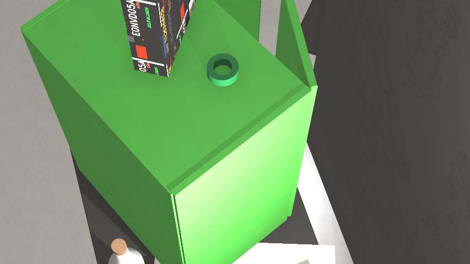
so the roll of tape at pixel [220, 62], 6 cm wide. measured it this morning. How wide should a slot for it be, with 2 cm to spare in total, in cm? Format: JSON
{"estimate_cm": 8}
